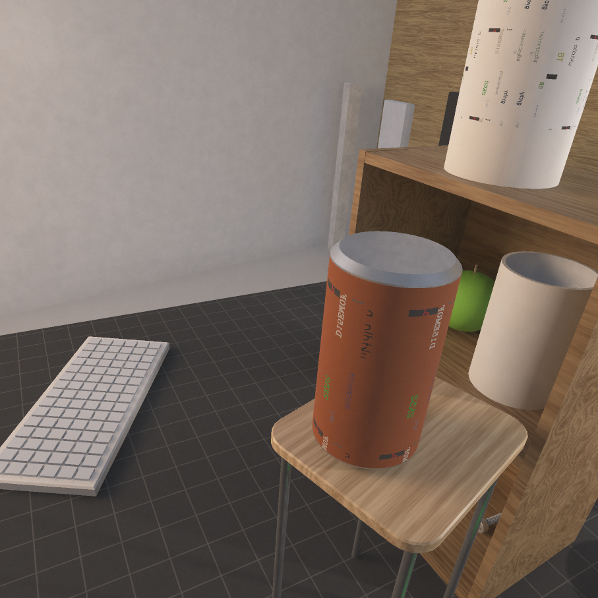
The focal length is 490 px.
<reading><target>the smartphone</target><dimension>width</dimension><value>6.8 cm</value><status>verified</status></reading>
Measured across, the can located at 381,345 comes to 6 cm.
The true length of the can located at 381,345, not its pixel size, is 13 cm.
